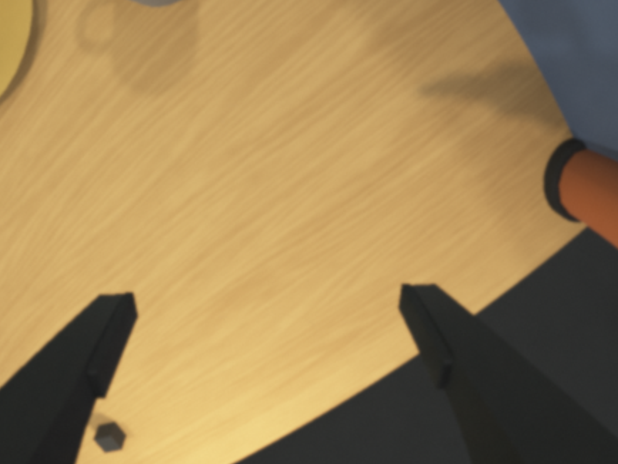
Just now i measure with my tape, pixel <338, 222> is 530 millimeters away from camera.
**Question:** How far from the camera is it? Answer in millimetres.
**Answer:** 530

